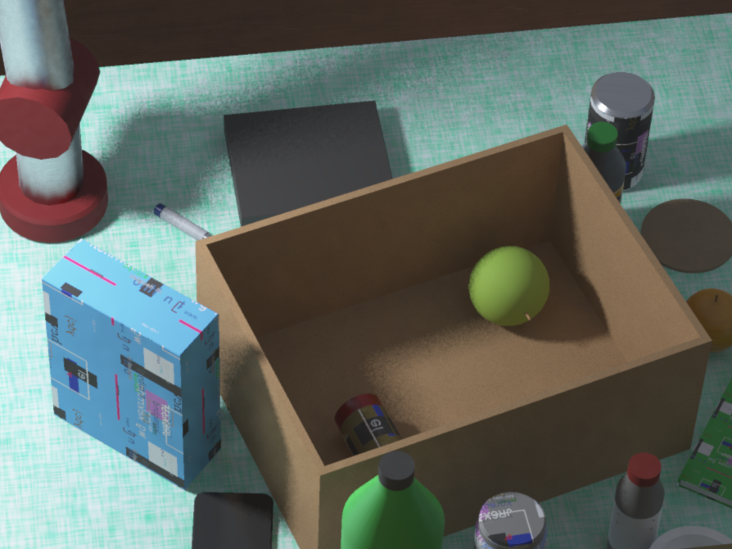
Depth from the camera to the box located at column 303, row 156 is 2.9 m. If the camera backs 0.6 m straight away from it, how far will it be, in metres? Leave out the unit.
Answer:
3.5
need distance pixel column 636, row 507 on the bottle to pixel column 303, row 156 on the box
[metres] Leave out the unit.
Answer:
0.58
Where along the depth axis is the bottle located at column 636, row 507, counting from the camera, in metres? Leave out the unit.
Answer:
2.54
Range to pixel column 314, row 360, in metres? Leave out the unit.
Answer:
2.75
